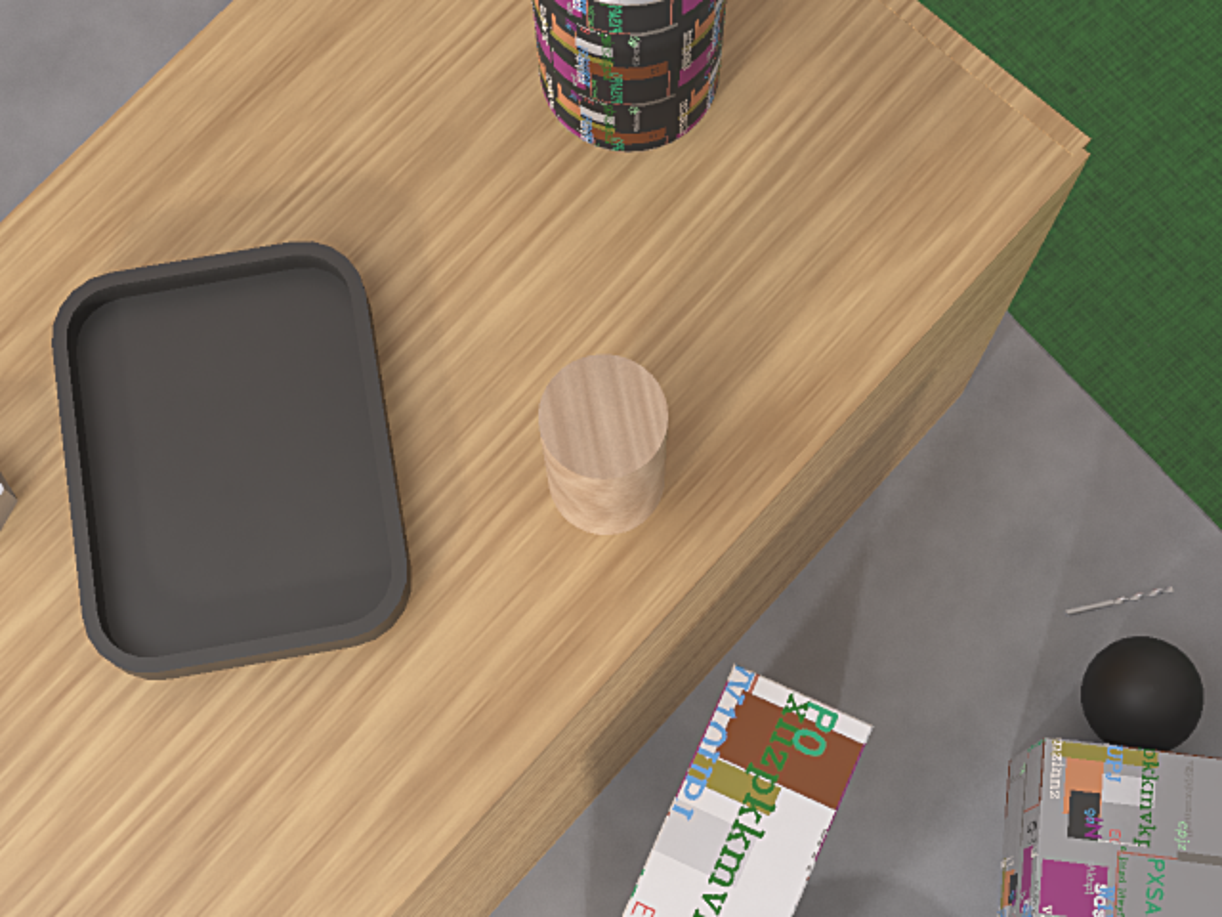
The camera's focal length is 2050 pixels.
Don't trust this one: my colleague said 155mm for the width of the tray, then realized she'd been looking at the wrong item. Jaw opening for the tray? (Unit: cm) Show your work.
Depth ≈ 70.3 cm
Opposite edges: (67, 485), (390, 435)
Apparent size = sqrt((390 - 67)^2 + (485 - 435)^2) = 327 px
Physical size = depth * apparent size / focal length = 70.3 * 327 / 2050 = 11.2 cm
